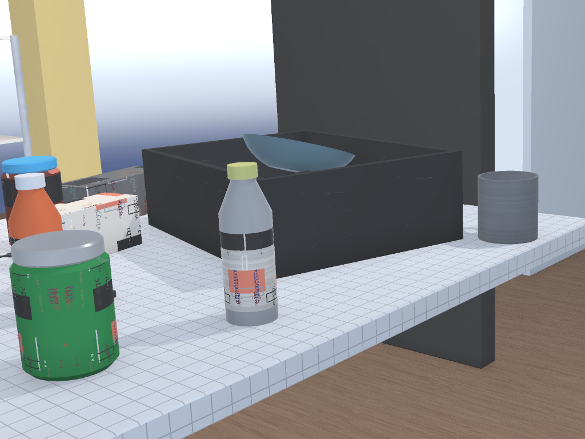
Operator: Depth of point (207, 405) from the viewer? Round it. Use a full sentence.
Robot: The range from the camera to point (207, 405) is 68cm.
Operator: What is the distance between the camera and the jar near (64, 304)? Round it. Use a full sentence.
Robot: Relative to the camera, the jar near (64, 304) sits at a depth of 70cm.
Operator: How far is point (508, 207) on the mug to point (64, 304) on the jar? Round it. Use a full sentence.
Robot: The straight-line distance between point (508, 207) on the mug and point (64, 304) on the jar is 61cm.
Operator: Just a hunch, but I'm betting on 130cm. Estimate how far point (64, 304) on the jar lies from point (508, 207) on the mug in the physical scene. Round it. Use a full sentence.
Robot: In the real scene, point (508, 207) on the mug and point (64, 304) on the jar are separated by 61cm, point to point.
